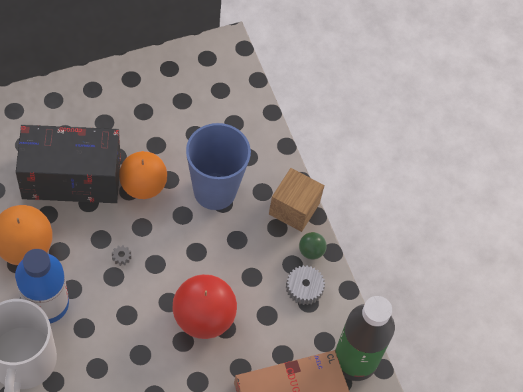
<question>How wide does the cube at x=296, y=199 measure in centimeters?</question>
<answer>roughly 5 cm</answer>
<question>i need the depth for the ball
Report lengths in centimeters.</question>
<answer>Somewhere near 140 cm.</answer>
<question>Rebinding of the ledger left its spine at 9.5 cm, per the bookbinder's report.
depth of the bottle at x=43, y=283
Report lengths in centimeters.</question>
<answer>Somewhere near 130 cm.</answer>
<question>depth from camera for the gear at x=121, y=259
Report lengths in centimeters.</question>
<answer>It's roughly 142 cm from the lens.</answer>
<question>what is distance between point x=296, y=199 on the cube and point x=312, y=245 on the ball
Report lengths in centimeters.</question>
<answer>It's about 6 cm.</answer>
